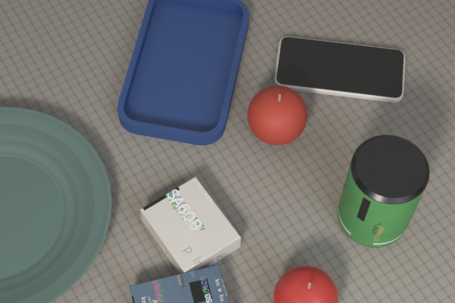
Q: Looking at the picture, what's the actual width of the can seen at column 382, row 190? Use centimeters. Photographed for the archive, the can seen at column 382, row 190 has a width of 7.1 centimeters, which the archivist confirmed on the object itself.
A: 7.1 centimeters
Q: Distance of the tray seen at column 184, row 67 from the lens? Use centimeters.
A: 100.3 centimeters
